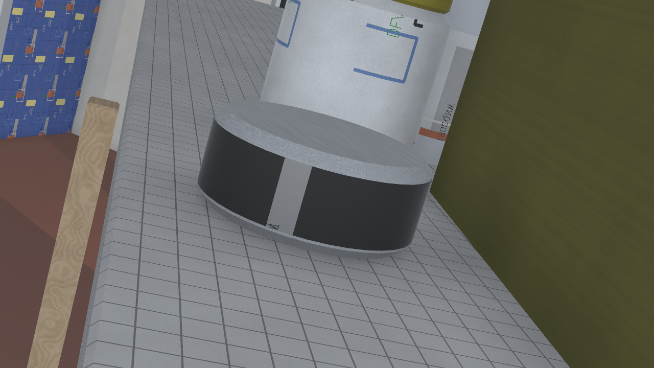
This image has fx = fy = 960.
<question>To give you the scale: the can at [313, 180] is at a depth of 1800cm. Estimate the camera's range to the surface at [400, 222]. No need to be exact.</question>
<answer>34cm, roughly.</answer>
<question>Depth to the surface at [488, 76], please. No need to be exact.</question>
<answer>I'd estimate 44cm.</answer>
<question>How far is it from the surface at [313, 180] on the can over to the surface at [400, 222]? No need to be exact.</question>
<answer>Straight line: 4cm.</answer>
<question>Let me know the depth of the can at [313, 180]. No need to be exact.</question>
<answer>About 32cm, going by the photo. Is 1800cm a typo?</answer>
